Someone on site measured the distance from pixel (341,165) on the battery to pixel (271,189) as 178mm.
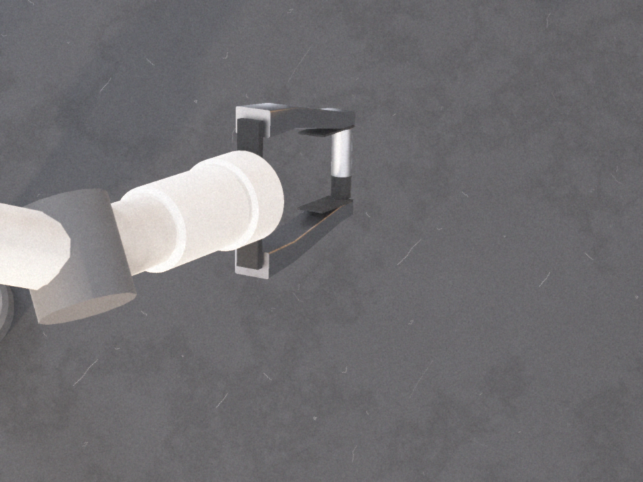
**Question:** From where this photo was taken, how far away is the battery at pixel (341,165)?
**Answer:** 1720mm

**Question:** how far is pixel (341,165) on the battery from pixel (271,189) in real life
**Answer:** 178mm

